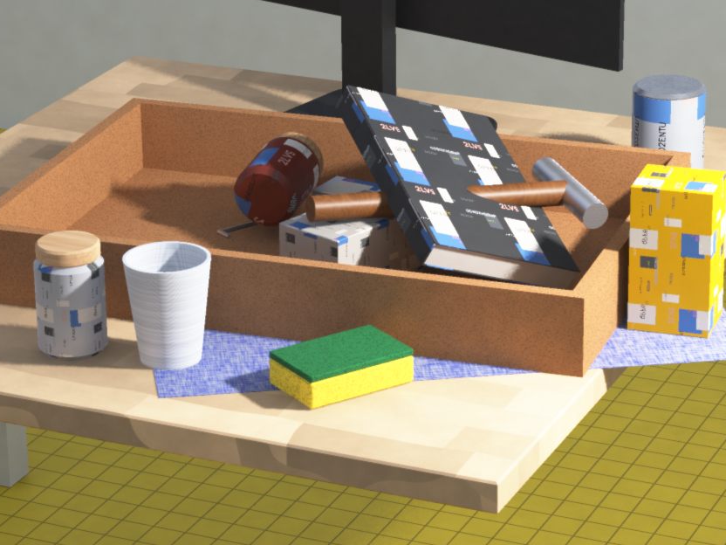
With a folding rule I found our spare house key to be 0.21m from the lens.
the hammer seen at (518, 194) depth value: 2.69m
